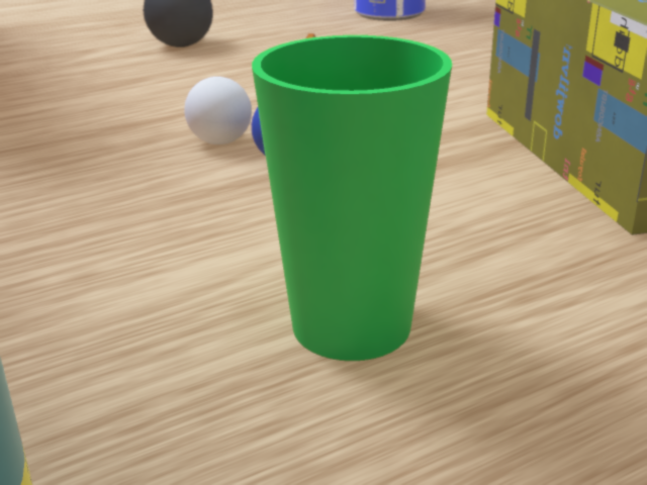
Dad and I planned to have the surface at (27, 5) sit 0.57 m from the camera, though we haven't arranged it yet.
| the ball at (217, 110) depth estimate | 0.474 m |
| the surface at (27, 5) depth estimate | 0.832 m |
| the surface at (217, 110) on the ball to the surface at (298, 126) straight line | 0.222 m |
